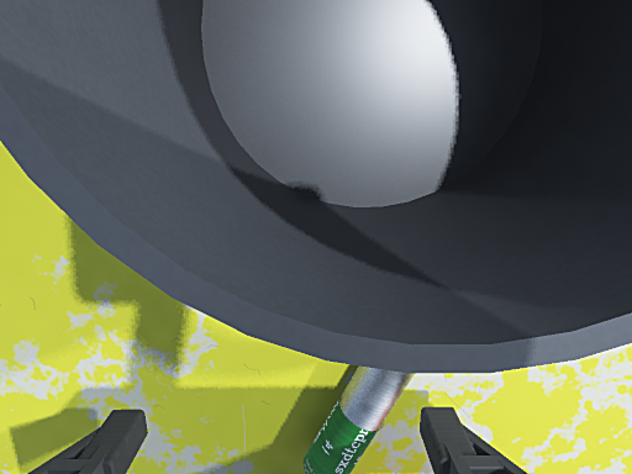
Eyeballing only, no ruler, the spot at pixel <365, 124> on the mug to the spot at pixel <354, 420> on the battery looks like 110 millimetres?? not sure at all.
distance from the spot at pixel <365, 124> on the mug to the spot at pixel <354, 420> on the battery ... 82 millimetres
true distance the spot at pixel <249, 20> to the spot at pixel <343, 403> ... 106 millimetres
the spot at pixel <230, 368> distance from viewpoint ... 123 millimetres
